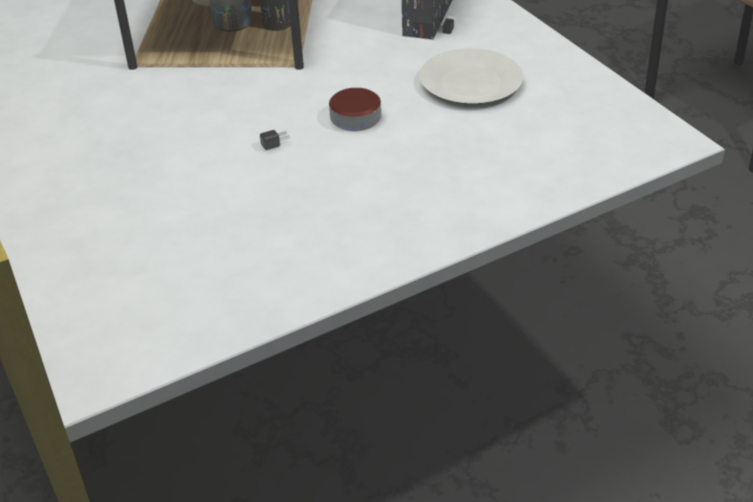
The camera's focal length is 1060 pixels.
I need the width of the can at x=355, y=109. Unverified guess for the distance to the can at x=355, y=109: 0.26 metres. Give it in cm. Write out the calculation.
Depth ~ 170.4 cm
Endpoints: (329, 108), (381, 108)
Size in pixels = 381 - 329 = 52 px
Actual size = depth * size in pixels / focal length = 170.4 * 52 / 1060 = 8.4 cm
